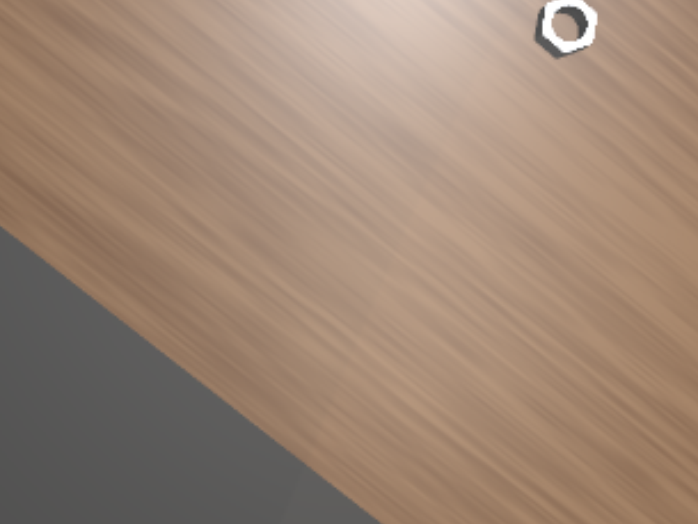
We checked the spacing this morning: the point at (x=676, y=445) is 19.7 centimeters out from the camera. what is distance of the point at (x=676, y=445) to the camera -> 19.7 centimeters
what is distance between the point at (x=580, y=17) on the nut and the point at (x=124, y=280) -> approx. 9.7 centimeters
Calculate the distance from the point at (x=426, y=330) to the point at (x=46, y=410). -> approx. 7.1 centimeters
